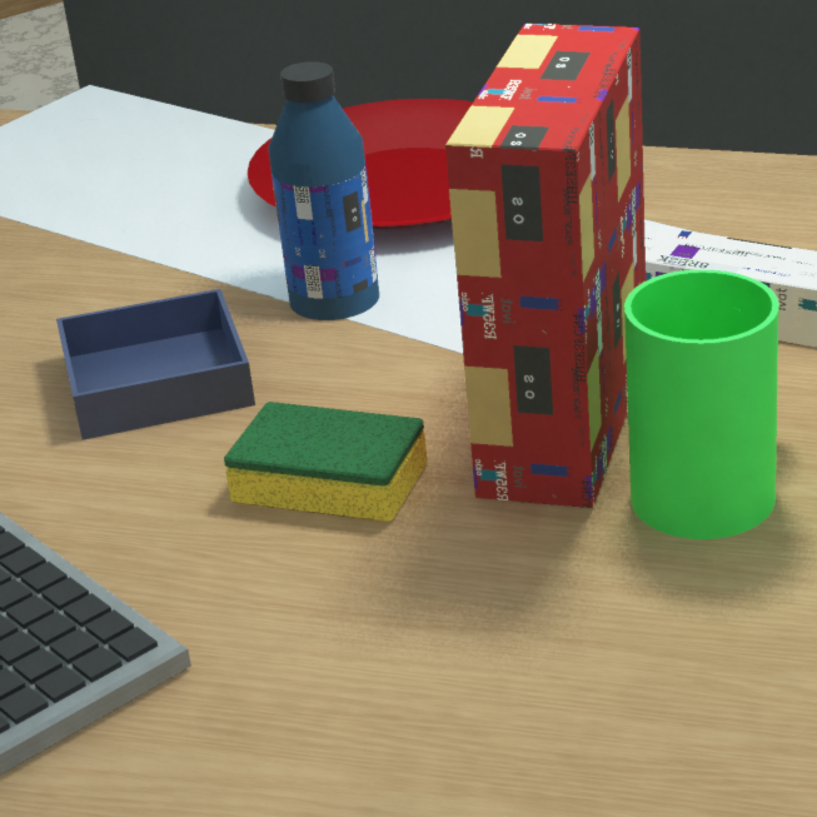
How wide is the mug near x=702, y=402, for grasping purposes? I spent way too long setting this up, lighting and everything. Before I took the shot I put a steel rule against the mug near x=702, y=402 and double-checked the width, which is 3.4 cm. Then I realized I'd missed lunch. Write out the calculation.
True size ~ 3.4 cm (your figure)
No estimate is needed, so the answer is 3.4 cm.
